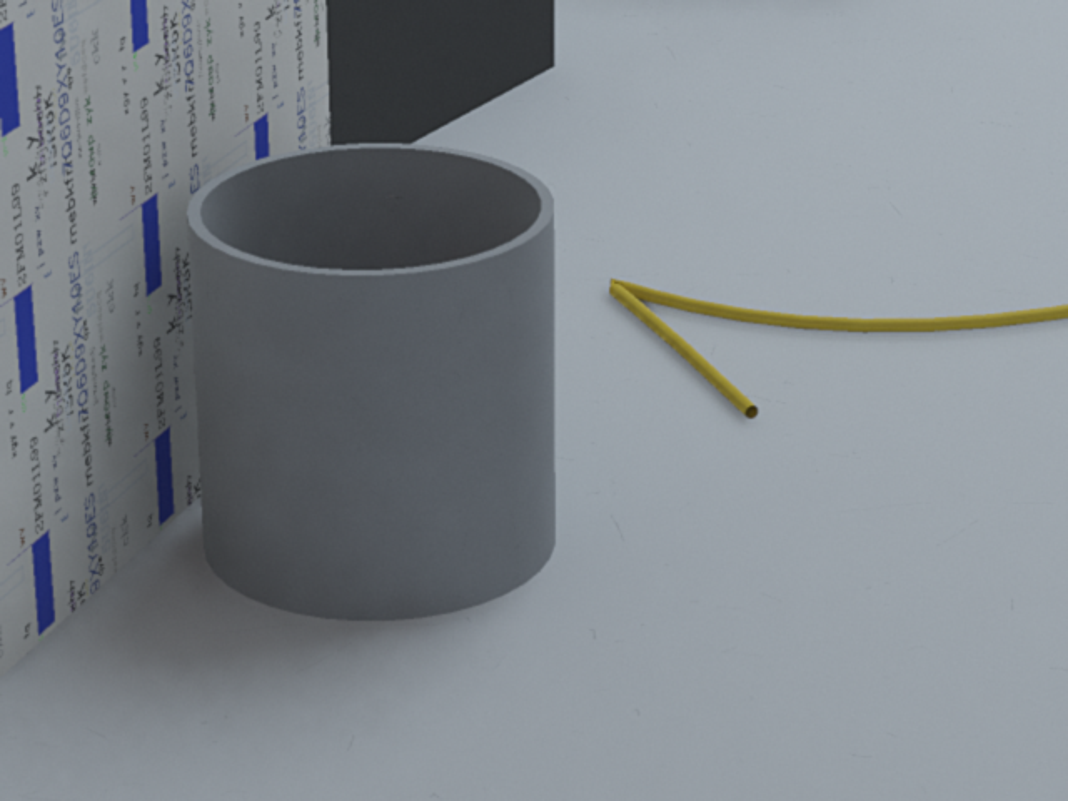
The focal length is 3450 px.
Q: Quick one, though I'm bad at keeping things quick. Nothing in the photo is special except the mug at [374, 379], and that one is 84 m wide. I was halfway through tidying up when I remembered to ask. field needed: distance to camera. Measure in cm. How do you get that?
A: 84 m can't be right, so I'll go by the picture.
Real size ≈ 8.4 cm
Edge pixels: (196, 384), (554, 380)
Apparent size = √((554 − 196)² + (384 − 380)²) = 358 px
Distance = focal length × real size ÷ apparent size = 3450 × 8.4 ÷ 358 = 80.9 cm
